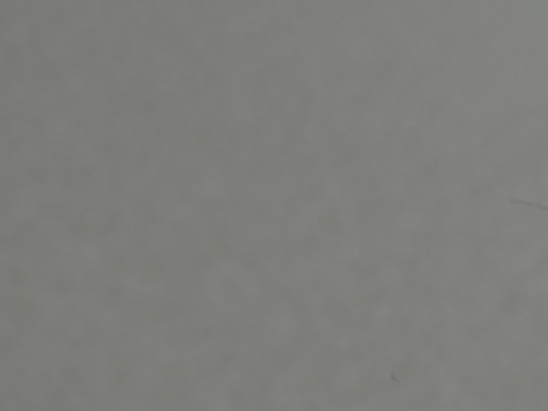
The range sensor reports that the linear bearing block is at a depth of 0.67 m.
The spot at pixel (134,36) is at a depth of 0.15 m.
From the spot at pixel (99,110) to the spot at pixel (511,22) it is 0.05 m.
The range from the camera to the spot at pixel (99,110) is 0.15 m.
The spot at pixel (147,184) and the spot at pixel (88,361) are 0.03 m apart.
